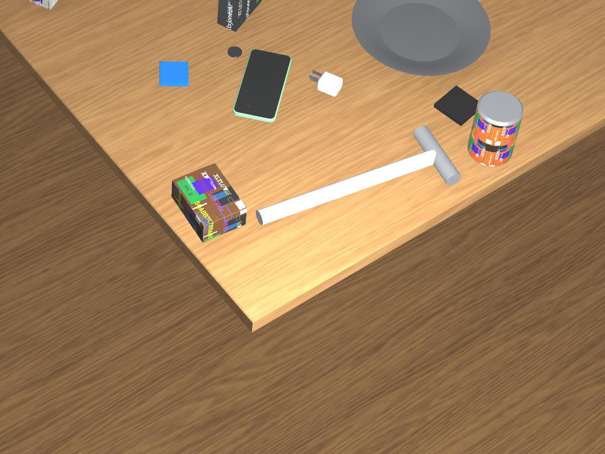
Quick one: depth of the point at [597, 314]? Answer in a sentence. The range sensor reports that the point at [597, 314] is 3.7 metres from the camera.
You said it's 3.7 metres.
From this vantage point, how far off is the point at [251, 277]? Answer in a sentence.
That's 2.58 metres.
